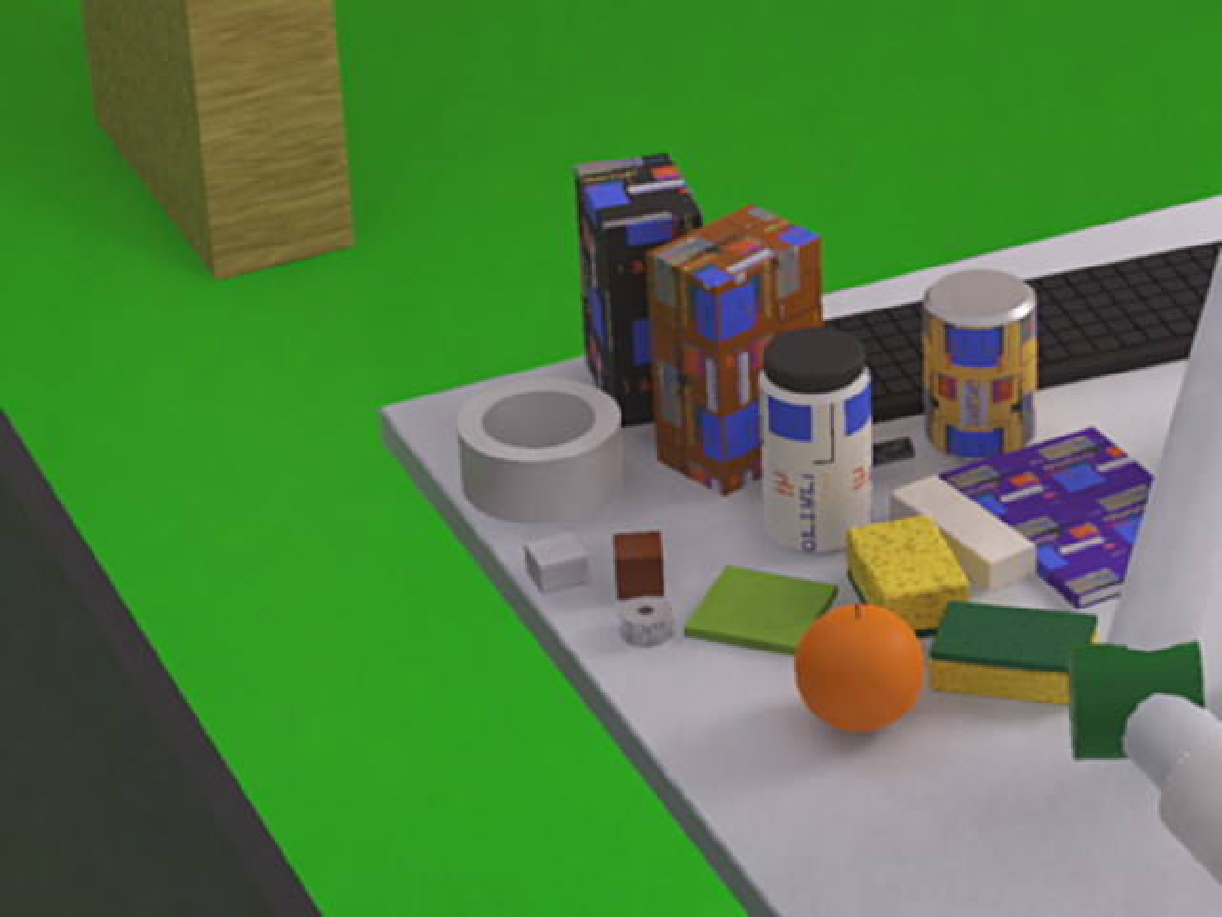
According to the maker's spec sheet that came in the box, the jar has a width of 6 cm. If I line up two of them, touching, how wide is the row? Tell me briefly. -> It works out to 12 cm.
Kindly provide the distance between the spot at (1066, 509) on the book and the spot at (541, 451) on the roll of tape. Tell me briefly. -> Straight line: 30 cm.
